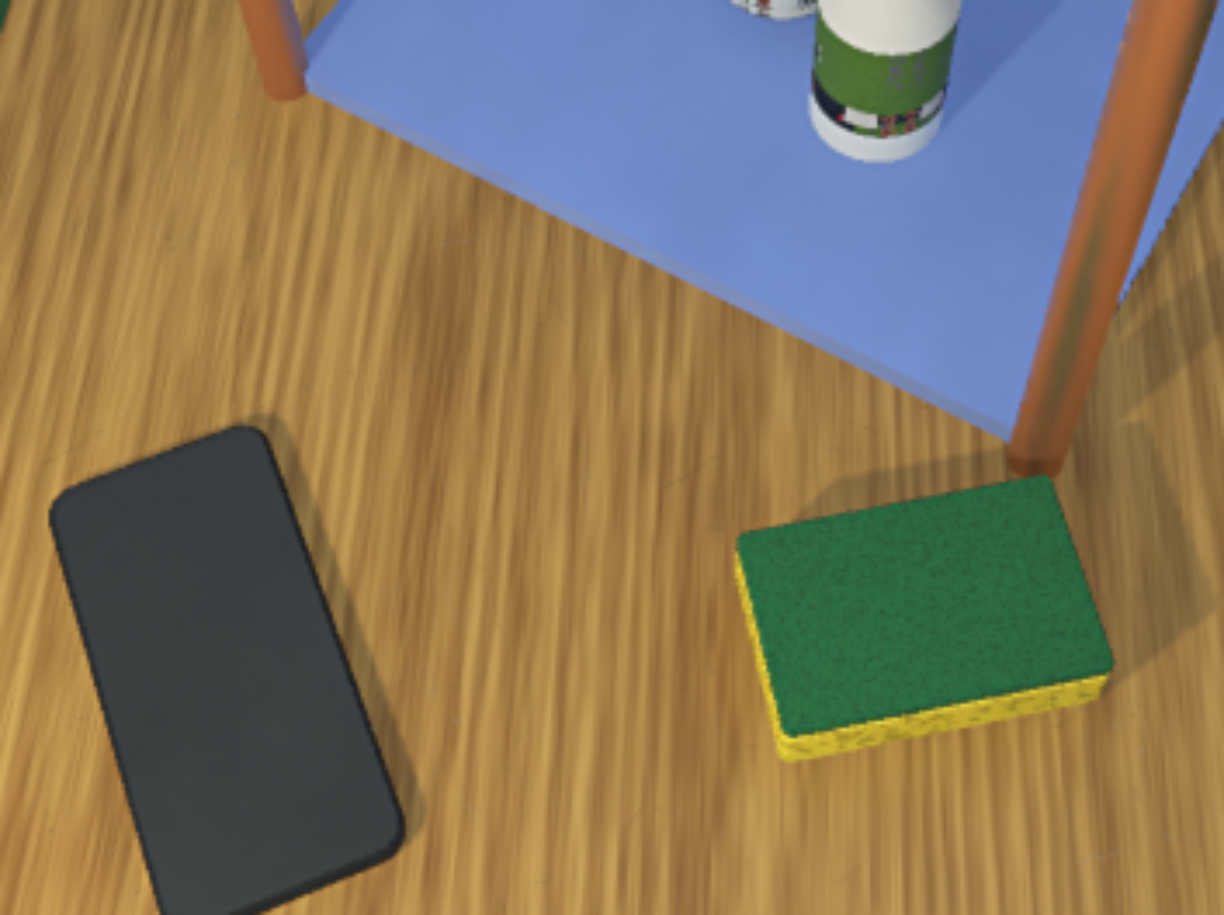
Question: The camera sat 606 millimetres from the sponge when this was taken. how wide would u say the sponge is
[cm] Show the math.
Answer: Distance from the camera ≈ 60.6 cm (from the question)
Opposite edges: (901, 504), (946, 728)
Size in pixels = √((946 - 901)² + (728 - 504)²) = 228 px
Focal length ≈ 2030 px
Physical size = distance from the camera · size in pixels / focal length = 60.6 · 228 / 2030 = 6.8 cm
